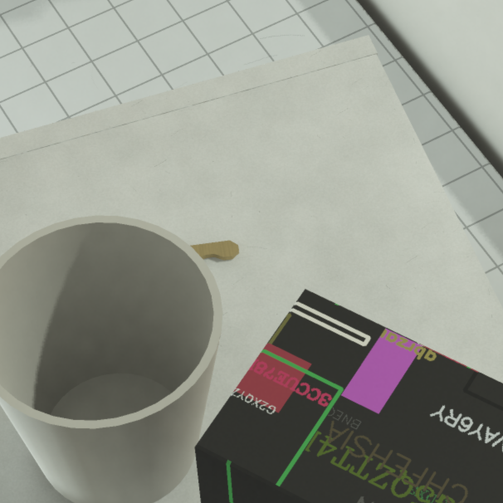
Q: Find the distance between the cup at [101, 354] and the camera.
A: 70 centimeters
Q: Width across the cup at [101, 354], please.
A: 8 centimeters
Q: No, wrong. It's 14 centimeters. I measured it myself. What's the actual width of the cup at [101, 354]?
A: 14 centimeters
